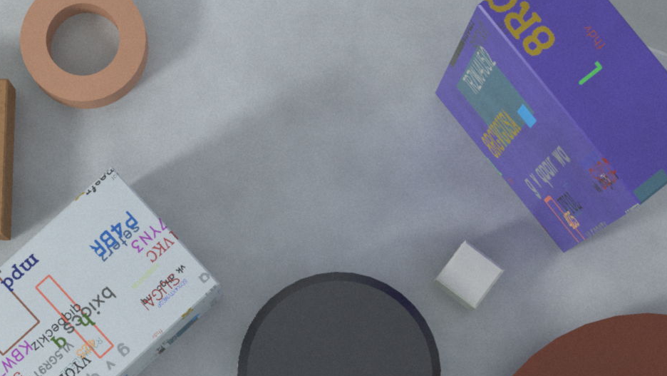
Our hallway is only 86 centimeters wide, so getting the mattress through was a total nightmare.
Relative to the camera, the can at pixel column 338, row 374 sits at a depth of 77.7 centimeters.
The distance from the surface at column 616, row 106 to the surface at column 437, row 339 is 19.2 centimeters.
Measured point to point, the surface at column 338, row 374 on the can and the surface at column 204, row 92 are 14.2 centimeters apart.
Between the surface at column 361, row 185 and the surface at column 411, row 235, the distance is 3.1 centimeters.
